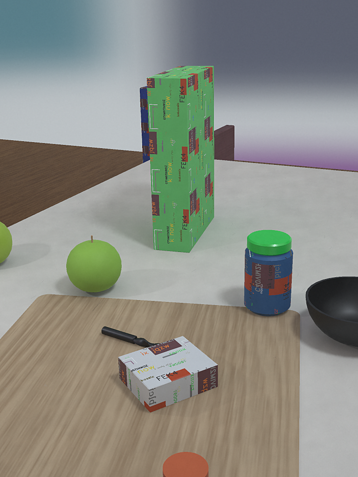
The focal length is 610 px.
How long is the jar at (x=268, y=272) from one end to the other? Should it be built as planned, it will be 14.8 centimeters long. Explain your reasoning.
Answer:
Distance from the camera ≈ 78.0 cm
Endpoints: (267, 316), (269, 229)
Span in pixels = √((269 − 267)² + (316 − 229)²) = 87 px
Physical span = distance from the camera × span in pixels ÷ focal length = 78.0 × 87 ÷ 610 = 11.1 cm
